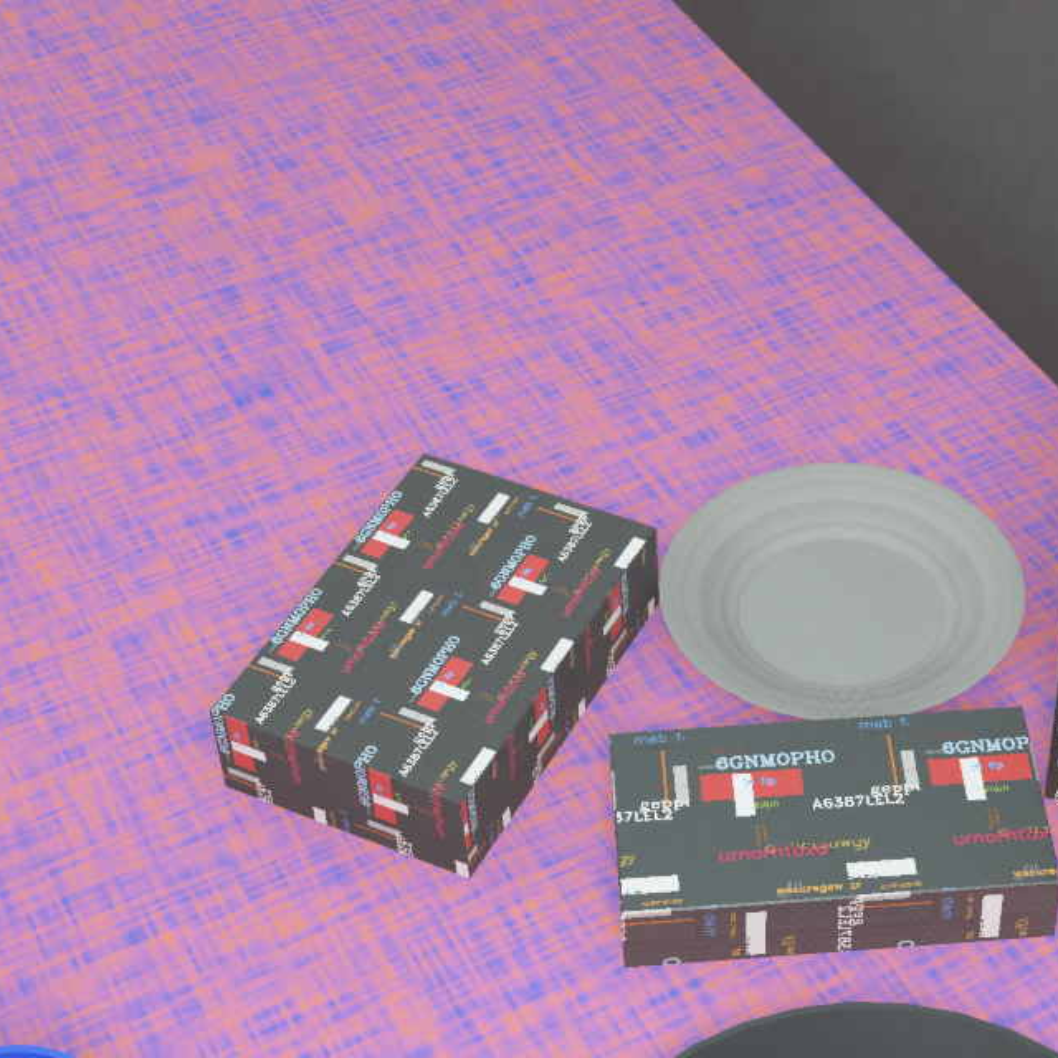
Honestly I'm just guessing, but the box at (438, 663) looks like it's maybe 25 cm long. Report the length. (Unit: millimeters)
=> 185 mm.
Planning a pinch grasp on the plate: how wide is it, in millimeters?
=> 166 mm.
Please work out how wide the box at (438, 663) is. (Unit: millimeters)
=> 129 mm.
